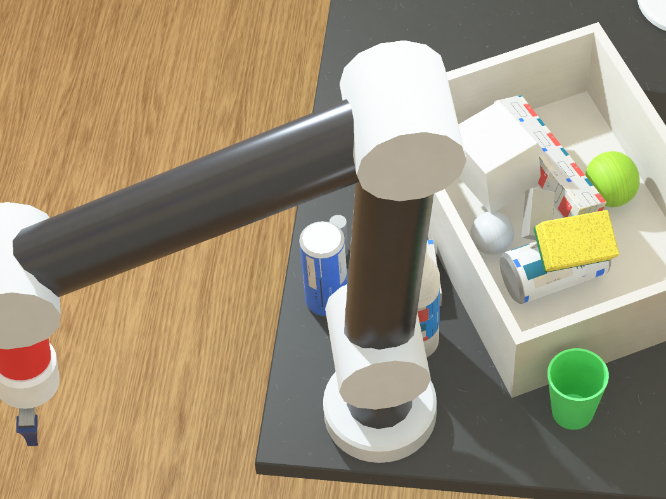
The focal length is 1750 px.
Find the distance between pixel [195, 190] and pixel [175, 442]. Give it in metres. 1.41
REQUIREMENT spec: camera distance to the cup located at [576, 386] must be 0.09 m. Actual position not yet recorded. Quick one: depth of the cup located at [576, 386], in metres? 2.06
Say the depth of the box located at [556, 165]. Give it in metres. 2.15
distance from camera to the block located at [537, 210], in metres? 2.1
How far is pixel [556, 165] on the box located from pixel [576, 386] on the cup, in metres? 0.28
